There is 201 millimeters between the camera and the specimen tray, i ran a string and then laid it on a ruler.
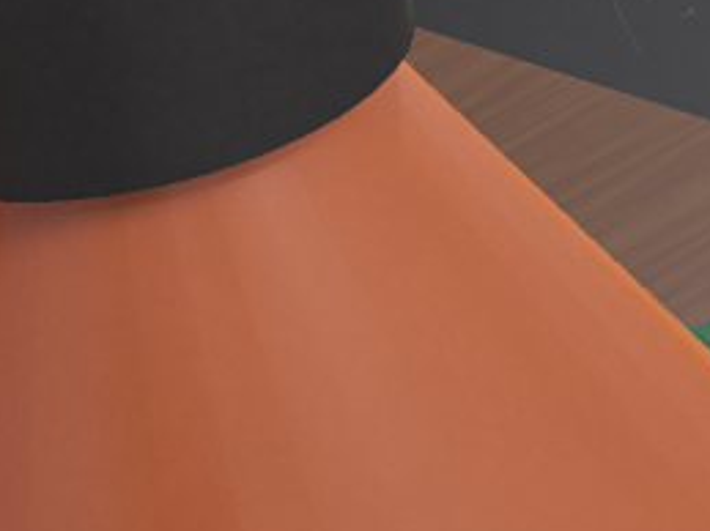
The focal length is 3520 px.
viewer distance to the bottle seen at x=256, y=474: 179 millimeters
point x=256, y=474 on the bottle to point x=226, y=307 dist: 9 millimeters
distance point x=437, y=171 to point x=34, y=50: 25 millimeters
